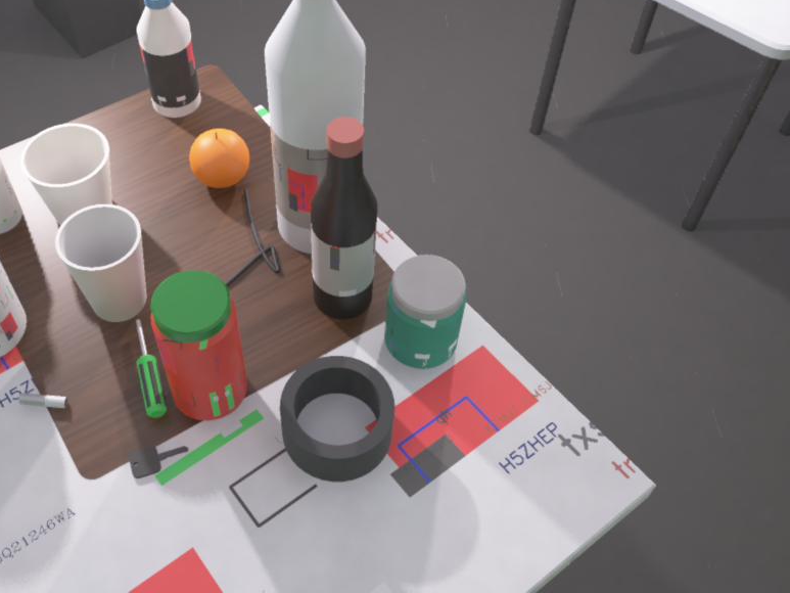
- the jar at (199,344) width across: 2.6 in
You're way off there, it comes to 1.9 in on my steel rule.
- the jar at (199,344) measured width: 1.9 in
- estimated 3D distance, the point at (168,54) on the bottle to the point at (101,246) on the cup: 7.2 in
